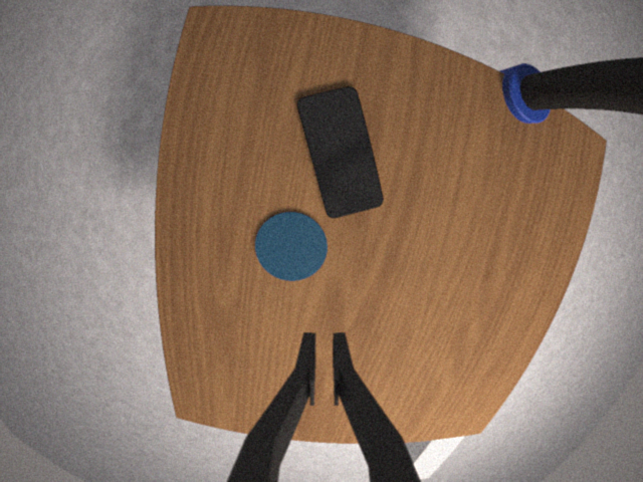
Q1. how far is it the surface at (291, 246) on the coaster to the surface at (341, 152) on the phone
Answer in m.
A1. 0.133

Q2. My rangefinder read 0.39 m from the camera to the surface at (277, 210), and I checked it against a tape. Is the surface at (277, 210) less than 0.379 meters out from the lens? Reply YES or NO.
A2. NO

